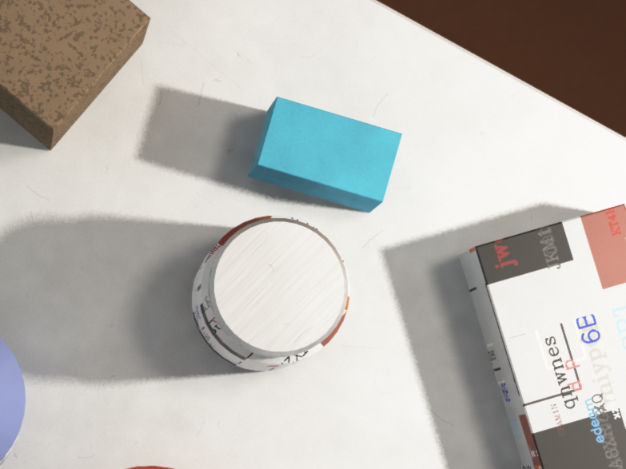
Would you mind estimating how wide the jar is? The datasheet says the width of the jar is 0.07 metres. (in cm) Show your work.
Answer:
True size = 7.0 cm, as given
So the width is 7.0 cm.
